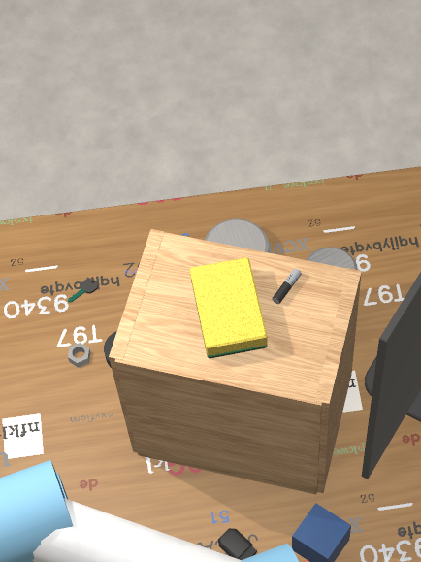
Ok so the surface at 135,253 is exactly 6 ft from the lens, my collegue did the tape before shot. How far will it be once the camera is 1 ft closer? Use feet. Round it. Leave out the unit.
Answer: 5
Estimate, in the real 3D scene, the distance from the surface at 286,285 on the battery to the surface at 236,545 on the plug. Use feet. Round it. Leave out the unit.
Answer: 1
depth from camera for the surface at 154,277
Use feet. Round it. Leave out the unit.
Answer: 5
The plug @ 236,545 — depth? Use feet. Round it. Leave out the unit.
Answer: 5
